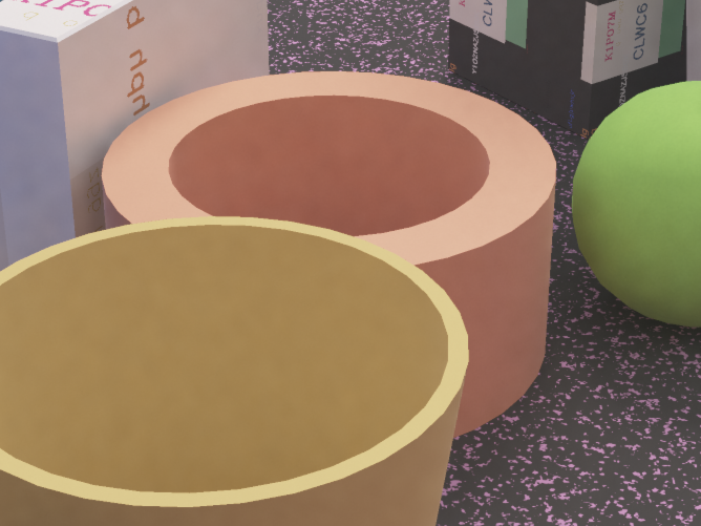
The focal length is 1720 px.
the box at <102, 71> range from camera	415 mm
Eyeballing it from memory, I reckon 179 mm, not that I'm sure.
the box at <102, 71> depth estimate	415 mm
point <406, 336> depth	280 mm
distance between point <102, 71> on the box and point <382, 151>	77 mm
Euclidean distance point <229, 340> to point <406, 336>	37 mm
